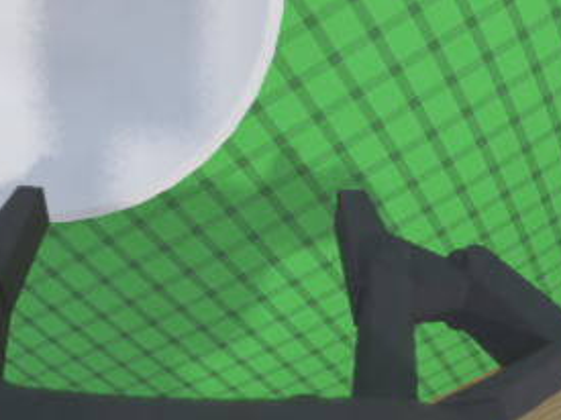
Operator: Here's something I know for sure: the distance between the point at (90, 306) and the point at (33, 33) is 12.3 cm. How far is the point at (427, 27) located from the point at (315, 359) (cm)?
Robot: 16.4
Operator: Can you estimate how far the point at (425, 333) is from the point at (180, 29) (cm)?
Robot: 18.8
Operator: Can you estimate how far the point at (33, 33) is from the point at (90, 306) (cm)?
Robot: 12.3
